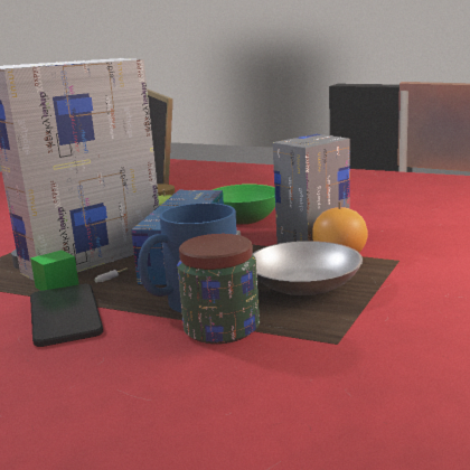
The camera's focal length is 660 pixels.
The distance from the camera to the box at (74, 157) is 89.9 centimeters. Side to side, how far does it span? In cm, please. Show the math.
Distance = 89.9 cm (given)
Opposite edges: (3, 174), (153, 149)
Size in pixels = √((153 - 3)² + (174 - 149)²) = 152 px
Real size = distance · size in pixels / focal length = 89.9 · 152 / 660 = 20.7 cm
